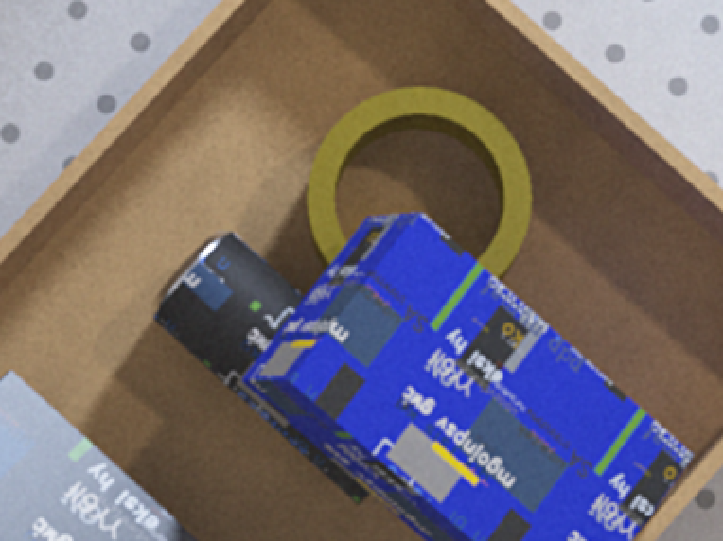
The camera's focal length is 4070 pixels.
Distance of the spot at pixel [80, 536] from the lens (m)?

1.77 m

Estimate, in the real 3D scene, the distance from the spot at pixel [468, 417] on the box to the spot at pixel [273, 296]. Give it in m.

0.12 m

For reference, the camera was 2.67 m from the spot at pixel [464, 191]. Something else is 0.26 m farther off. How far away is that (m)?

2.93 m

